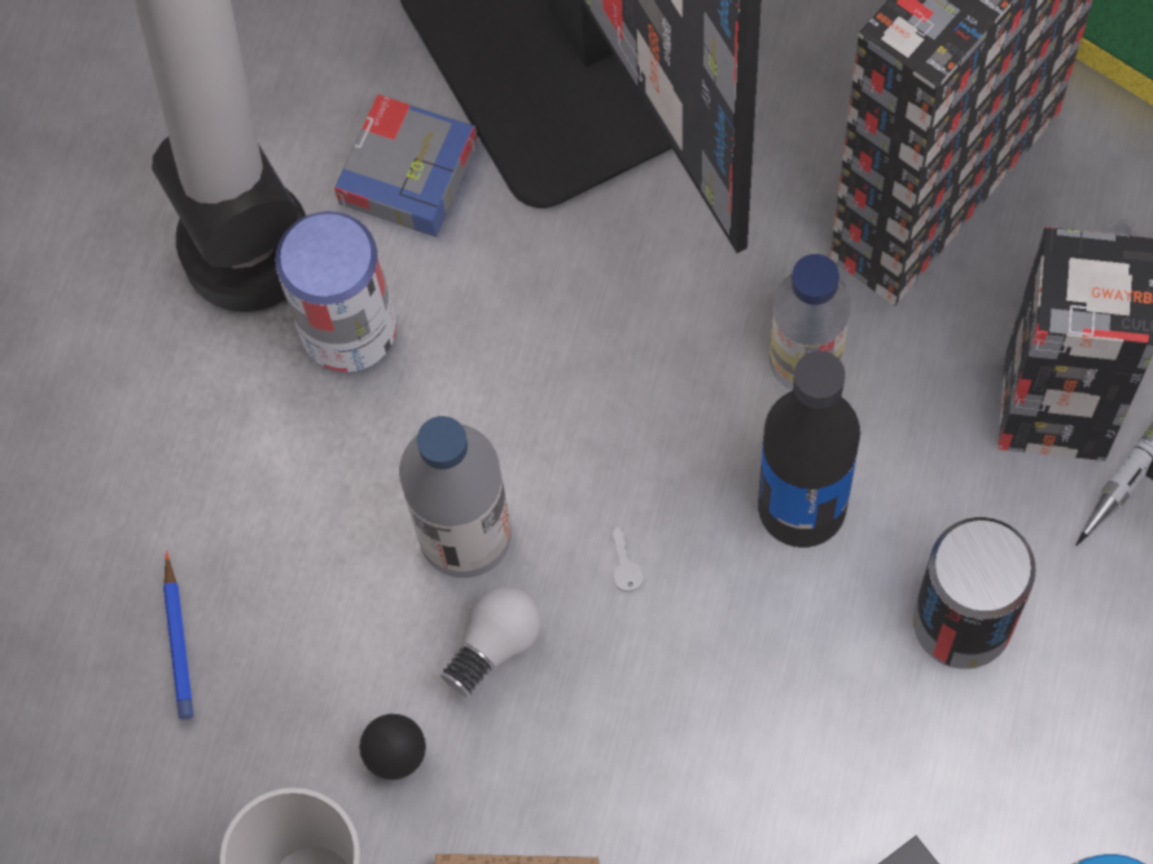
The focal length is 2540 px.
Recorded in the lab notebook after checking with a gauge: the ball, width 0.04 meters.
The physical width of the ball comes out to 0.04 meters.
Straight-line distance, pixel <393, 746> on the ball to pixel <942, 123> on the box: 0.5 meters.
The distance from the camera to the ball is 1.54 meters.
